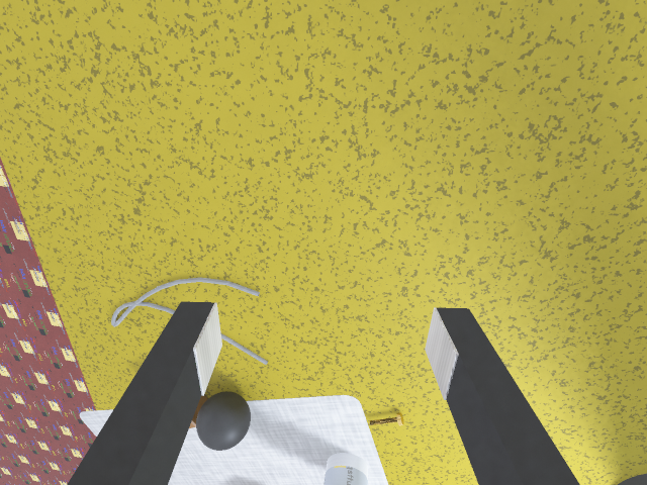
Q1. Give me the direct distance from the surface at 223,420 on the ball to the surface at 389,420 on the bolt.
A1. 172 millimetres.

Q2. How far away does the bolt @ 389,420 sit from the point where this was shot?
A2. 360 millimetres.

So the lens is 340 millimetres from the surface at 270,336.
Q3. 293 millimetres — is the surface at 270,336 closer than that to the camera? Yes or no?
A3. No.

